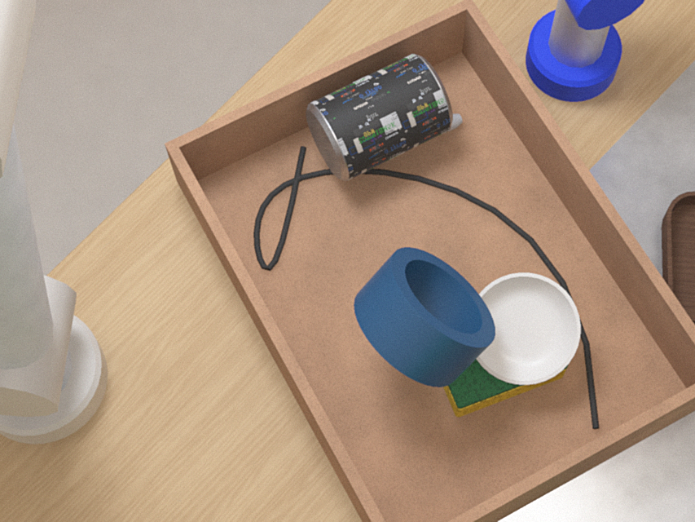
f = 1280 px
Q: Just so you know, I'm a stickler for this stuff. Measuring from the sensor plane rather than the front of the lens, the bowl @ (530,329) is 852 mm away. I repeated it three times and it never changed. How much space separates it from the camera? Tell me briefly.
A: No need to estimate: it's 852 mm.
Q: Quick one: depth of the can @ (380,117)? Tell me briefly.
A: 882 mm.
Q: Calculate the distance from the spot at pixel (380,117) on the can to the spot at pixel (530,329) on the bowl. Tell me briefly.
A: Straight line: 177 mm.
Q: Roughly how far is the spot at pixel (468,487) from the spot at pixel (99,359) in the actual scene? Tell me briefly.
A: It comes to 262 mm.
